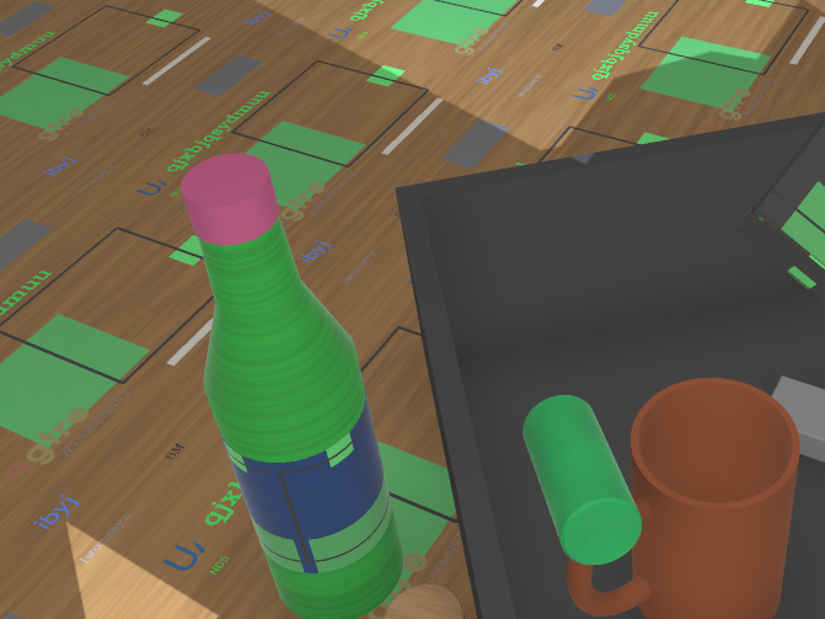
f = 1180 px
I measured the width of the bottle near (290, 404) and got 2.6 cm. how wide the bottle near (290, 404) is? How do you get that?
Actual size ≈ 2.6 cm (given)
There's nothing to calculate: the width is 2.6 cm.
